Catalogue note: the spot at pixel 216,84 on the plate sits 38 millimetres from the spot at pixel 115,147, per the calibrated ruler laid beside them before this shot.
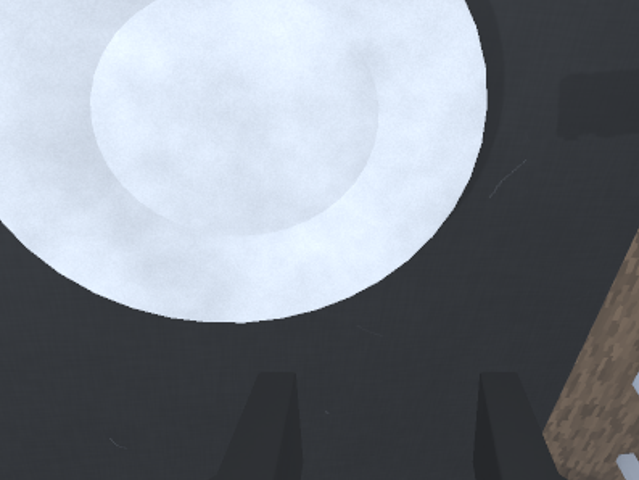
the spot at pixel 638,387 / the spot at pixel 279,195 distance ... 1231 millimetres.
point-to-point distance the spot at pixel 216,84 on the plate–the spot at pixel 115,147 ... 38 millimetres.
